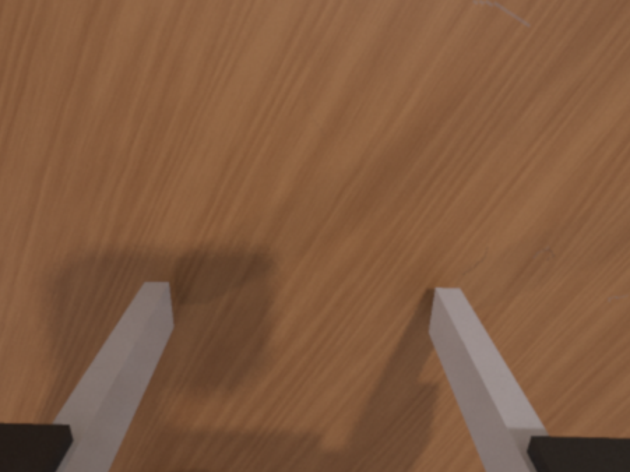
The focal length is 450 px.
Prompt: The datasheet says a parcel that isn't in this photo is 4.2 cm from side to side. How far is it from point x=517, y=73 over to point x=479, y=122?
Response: approx. 1.2 cm

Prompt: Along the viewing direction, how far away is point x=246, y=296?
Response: approx. 11.4 cm

